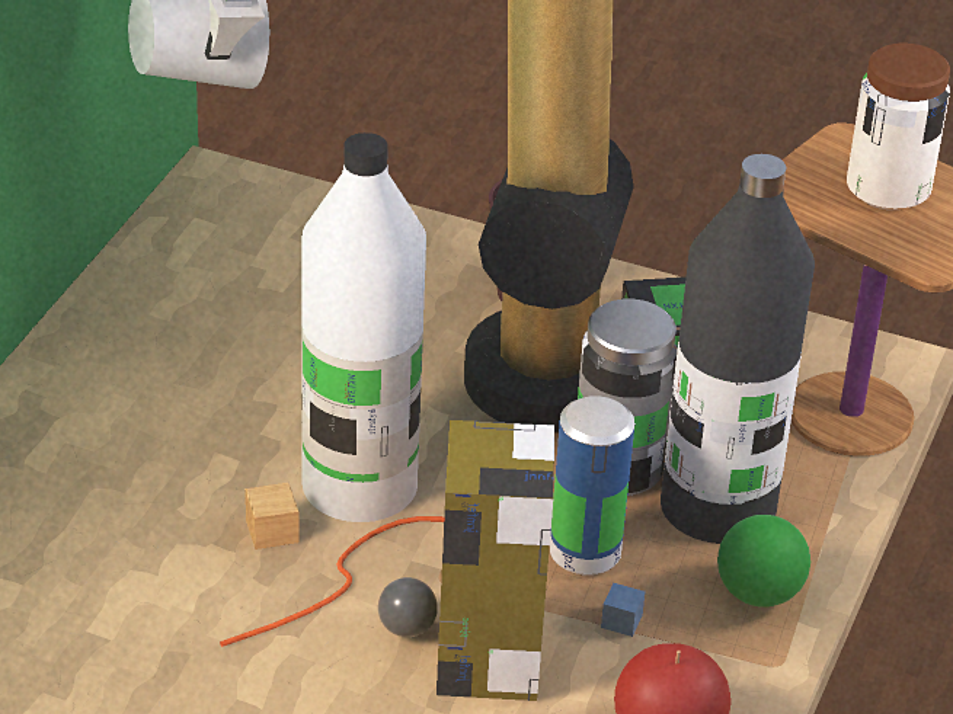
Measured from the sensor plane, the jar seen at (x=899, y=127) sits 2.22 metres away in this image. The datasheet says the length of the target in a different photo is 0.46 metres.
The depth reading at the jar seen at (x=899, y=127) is 2.22 metres.
